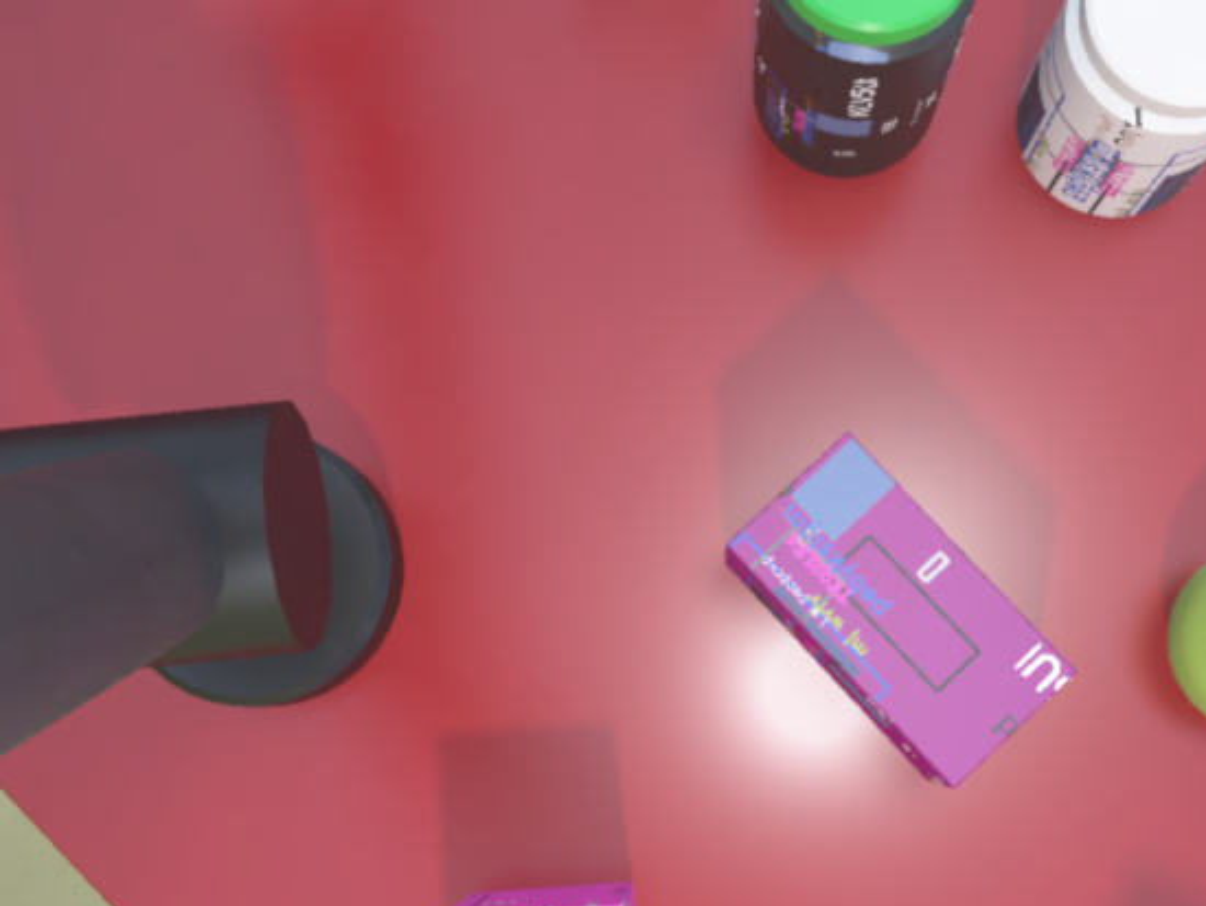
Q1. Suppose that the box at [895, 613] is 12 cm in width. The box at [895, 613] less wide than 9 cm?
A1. no

